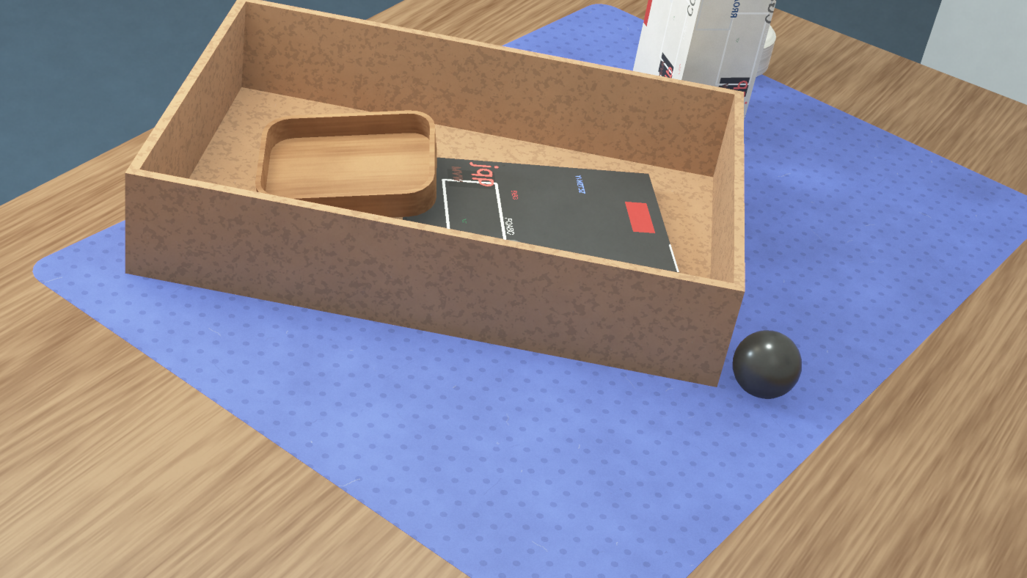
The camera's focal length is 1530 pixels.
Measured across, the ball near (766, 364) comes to 41 mm.
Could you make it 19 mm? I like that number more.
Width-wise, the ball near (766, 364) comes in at 41 mm.
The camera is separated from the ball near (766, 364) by 933 mm.
